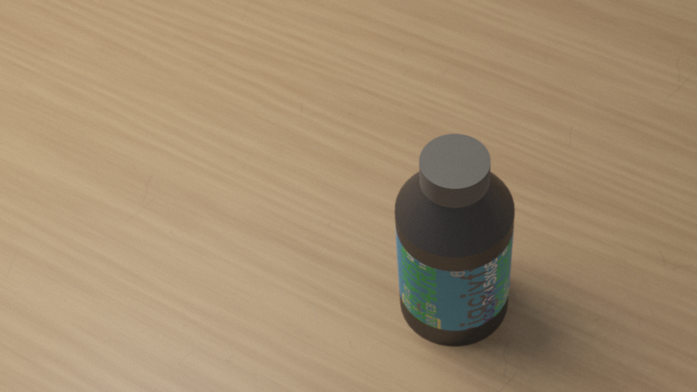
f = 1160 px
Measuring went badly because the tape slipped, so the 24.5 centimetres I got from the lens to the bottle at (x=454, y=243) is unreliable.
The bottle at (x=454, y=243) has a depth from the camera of 49.2 centimetres.
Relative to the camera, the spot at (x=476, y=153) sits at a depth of 48.6 centimetres.
